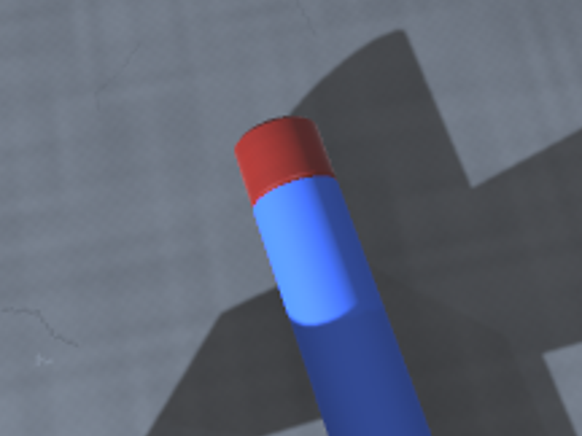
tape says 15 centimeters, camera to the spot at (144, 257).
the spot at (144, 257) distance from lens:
15 centimeters
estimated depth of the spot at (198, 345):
14 centimeters
